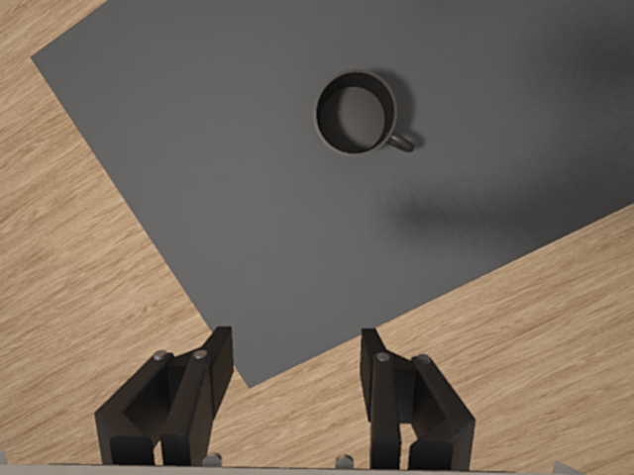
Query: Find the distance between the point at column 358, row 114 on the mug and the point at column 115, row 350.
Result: ~1375 mm
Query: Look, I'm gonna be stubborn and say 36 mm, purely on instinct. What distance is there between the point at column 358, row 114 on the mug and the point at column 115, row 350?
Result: ~1375 mm
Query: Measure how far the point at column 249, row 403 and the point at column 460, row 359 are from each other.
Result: ~807 mm
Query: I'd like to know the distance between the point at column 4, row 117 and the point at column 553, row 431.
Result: ~2235 mm
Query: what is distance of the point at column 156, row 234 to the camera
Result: ~550 mm
